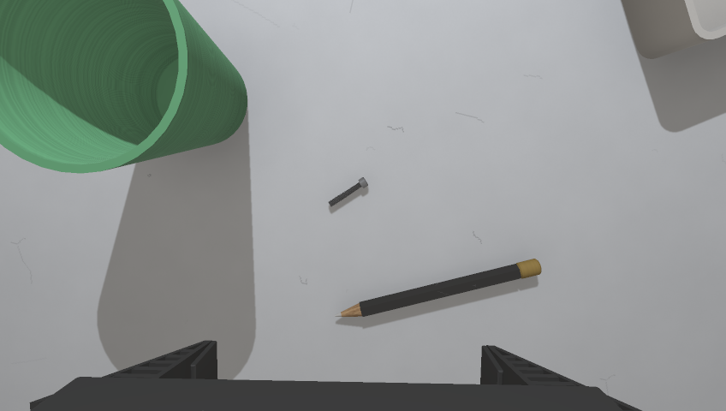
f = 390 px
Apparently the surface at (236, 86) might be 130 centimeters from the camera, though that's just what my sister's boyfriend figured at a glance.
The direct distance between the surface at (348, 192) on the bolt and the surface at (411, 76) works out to 7.9 centimeters.
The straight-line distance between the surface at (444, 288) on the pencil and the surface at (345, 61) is 15 centimeters.
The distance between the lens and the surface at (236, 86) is 20.7 centimeters.
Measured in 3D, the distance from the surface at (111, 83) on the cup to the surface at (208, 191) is 7.7 centimeters.
